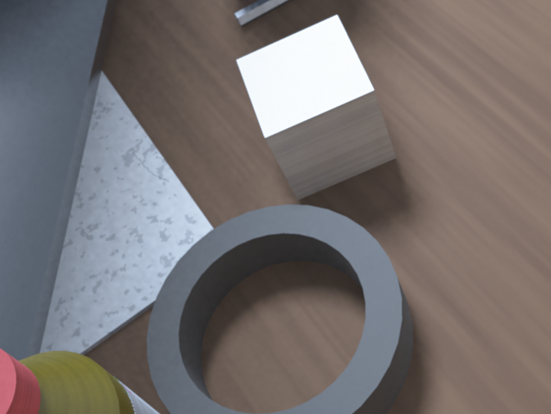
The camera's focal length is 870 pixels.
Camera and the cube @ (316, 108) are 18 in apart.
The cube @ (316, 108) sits 18 in from the camera.
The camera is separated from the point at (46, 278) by 20 in.
